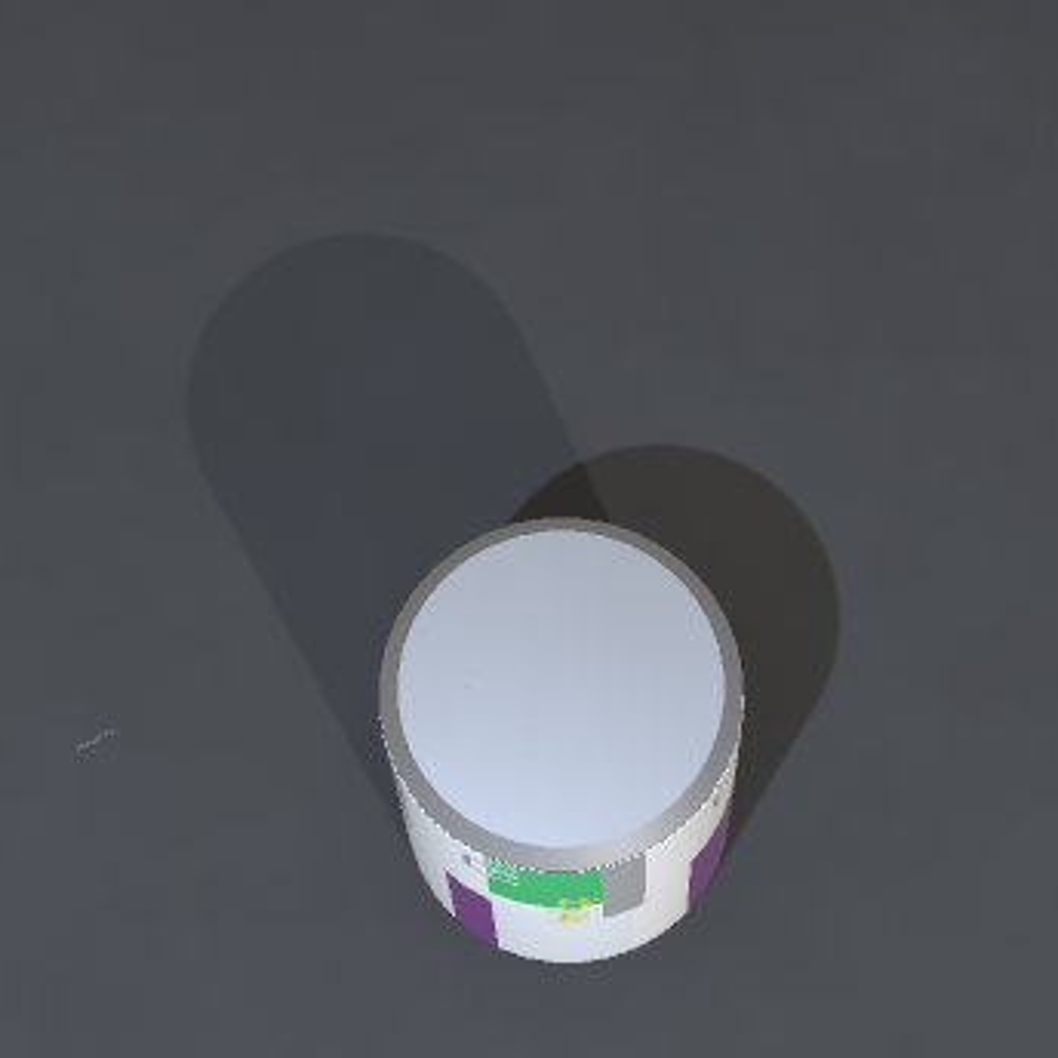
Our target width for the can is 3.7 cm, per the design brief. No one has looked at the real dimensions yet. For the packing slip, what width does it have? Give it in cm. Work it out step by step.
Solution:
Distance ~ 74.9 cm
Endpoints: (385, 739), (736, 739)
Span in pixels = 736 - 385 = 351 px
Focal length ~ 3720 px
Real span = distance * span in pixels / focal length = 74.9 * 351 / 3720 = 7.1 cm
